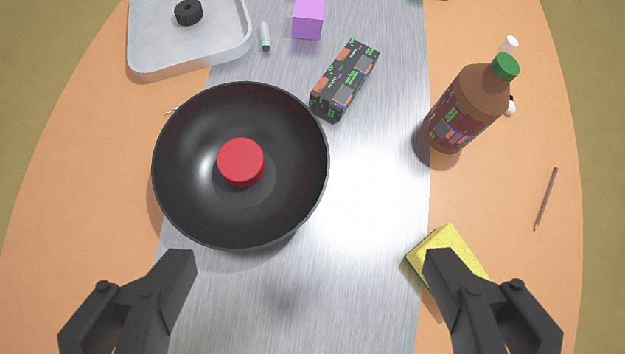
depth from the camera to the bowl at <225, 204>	0.365 metres
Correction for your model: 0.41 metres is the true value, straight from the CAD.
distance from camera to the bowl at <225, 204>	0.41 metres
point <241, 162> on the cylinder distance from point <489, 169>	0.382 metres
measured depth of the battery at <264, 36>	0.49 metres
